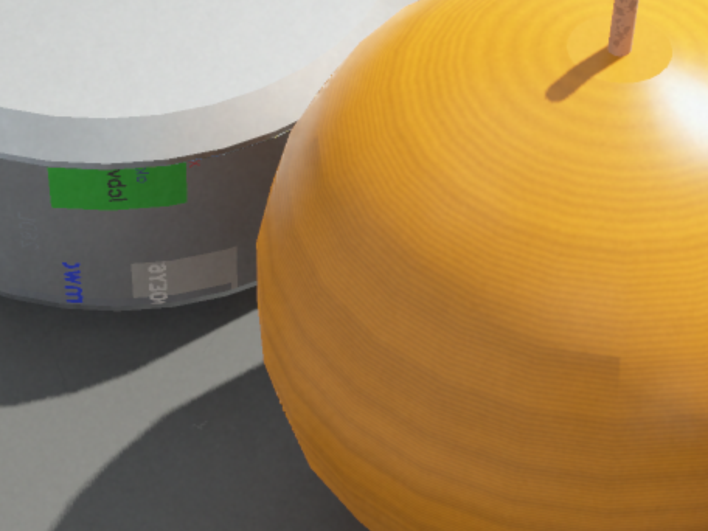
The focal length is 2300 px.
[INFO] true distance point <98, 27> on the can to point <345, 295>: 74 millimetres.
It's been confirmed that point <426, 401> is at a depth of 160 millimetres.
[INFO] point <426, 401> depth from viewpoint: 160 millimetres.
